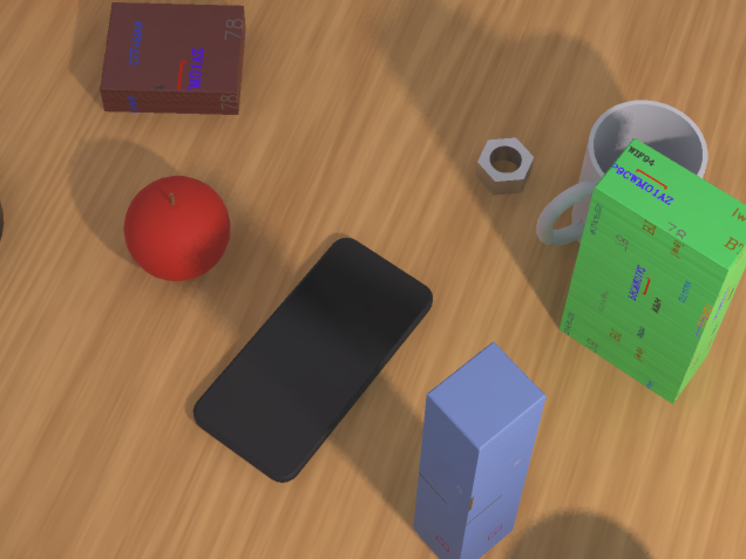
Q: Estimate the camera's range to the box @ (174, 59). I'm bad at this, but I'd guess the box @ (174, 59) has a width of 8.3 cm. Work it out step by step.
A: Physical size ≈ 9.1 cm
Edge pixels: (104, 56), (241, 60)
Size in pixels = sqrt((241 - 104)^2 + (60 - 56)^2) = 137 px
Focal length ≈ 1600 px
Distance from the camera = focal length * physical size / size in pixels = 1600 * 9.1 / 137 = 106.3 cm
